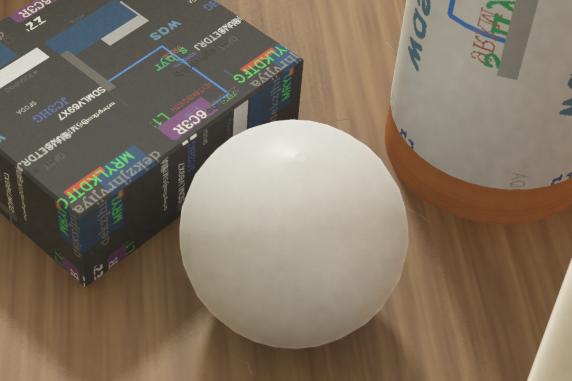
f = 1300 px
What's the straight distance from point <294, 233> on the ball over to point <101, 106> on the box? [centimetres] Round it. 8 centimeters
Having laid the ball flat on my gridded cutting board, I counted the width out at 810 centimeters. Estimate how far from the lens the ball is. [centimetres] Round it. 30 centimeters
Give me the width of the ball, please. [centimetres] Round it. Roughly 5 centimeters. The 810 centimeters figure must have the wrong number or unit.
